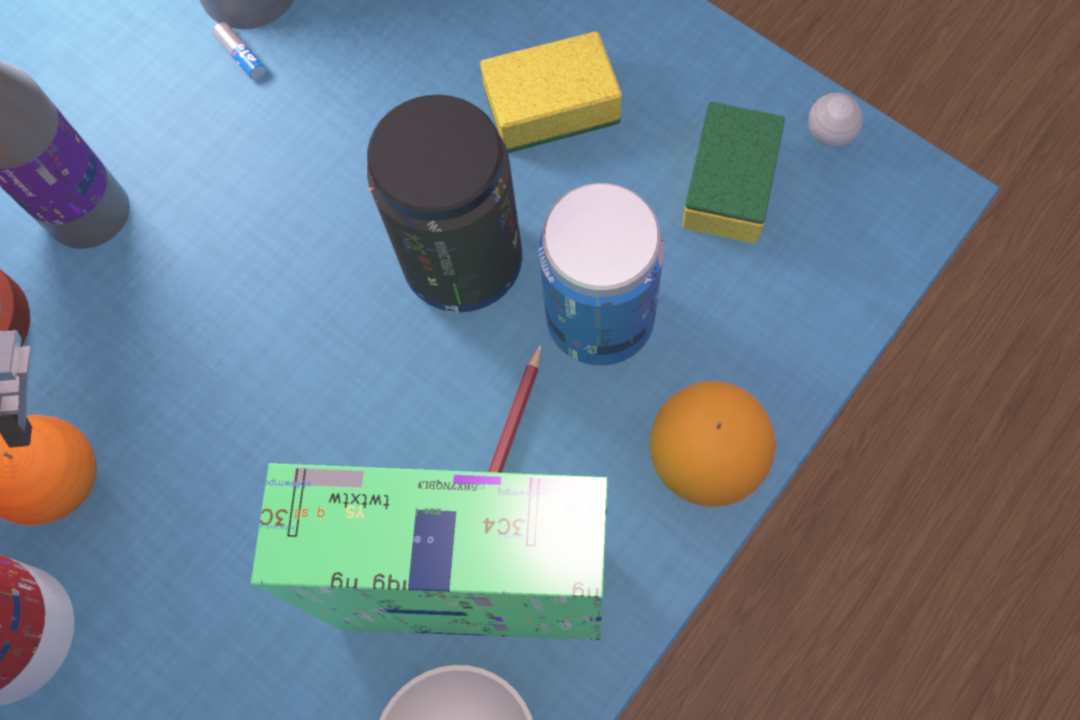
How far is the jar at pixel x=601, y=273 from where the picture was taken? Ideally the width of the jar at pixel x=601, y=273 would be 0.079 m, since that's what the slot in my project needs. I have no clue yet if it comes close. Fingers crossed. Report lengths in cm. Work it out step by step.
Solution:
True size ≈ 7.2 cm
Edge pixels: (541, 274), (660, 274)
Size in the image = 660 - 541 = 119 px
Focal length ≈ 1120 px
Depth = focal length × true size / size in the image = 1120 × 7.2 / 119 = 67.8 cm
